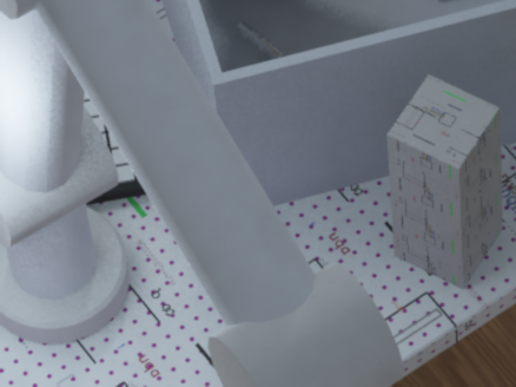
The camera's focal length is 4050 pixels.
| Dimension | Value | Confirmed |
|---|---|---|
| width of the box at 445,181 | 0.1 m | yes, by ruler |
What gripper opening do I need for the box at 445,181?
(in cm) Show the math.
Actual span = 10.0 cm (from the question)
So the width is 10.0 cm.
